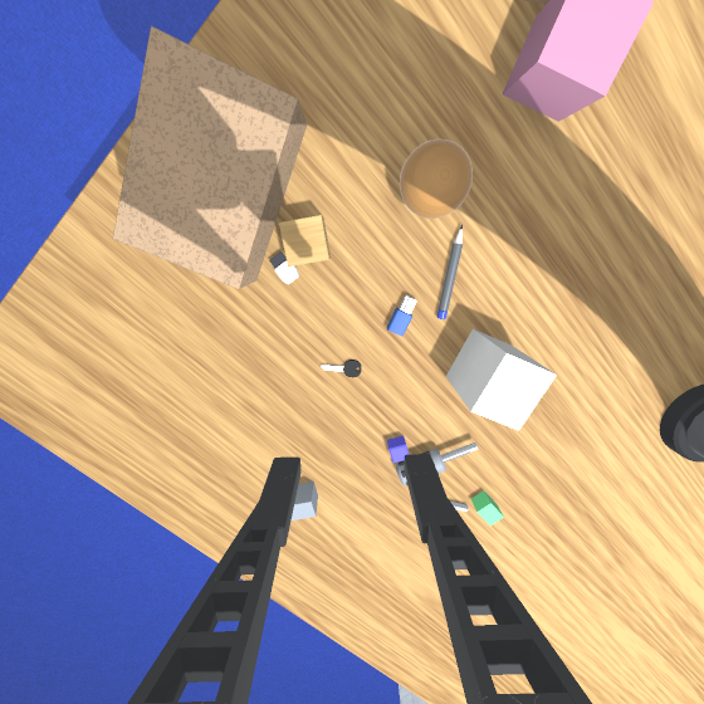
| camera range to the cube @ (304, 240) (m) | 0.275 |
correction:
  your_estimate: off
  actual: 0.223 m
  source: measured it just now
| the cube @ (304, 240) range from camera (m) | 0.223 |
